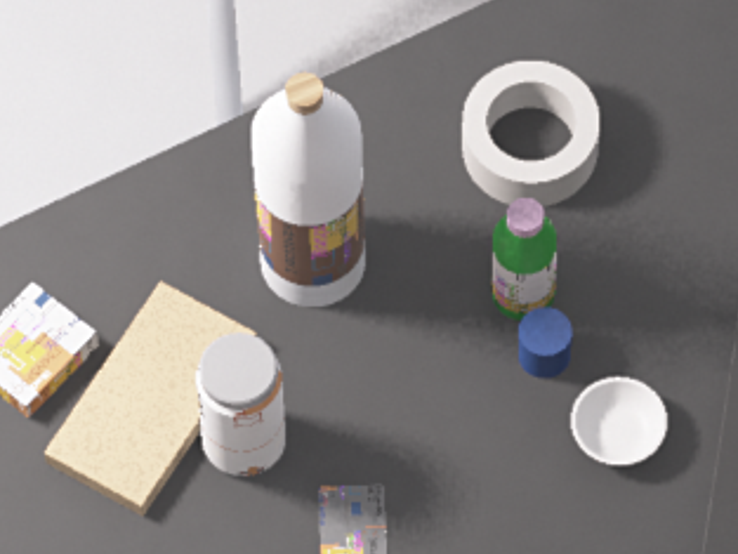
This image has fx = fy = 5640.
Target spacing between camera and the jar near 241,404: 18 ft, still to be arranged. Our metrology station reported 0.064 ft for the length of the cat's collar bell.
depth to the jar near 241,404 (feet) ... 15
